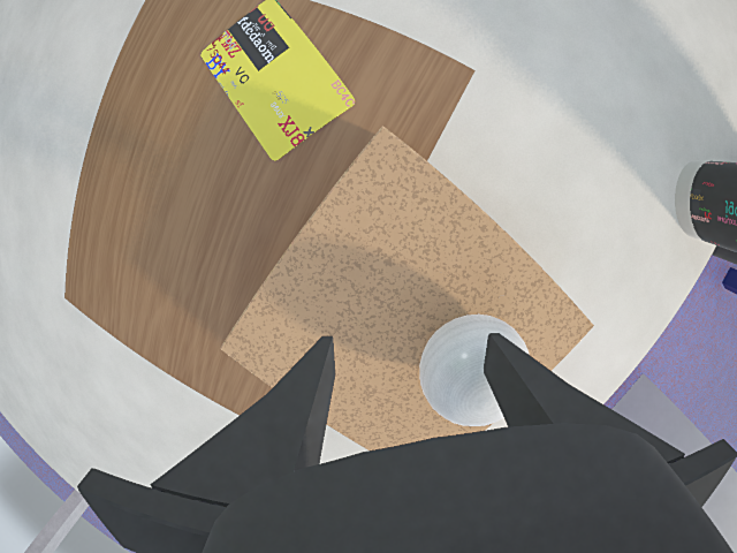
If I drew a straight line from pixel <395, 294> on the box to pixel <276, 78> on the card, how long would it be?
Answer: ~0.128 m
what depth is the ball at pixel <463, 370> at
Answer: ~0.105 m
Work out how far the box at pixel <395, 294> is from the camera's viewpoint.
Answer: ~0.139 m
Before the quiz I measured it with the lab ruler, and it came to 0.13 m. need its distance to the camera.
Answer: 0.13 m
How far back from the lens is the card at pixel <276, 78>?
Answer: ~0.148 m
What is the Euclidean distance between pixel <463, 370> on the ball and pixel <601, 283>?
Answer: ~0.128 m
